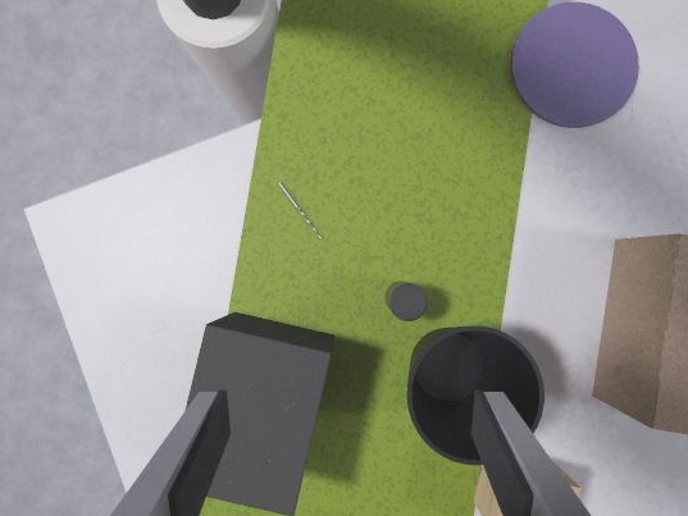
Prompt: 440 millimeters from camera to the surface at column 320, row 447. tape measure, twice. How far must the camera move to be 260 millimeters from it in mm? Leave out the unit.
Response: 180

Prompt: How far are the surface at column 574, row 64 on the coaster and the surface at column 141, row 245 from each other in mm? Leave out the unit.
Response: 487

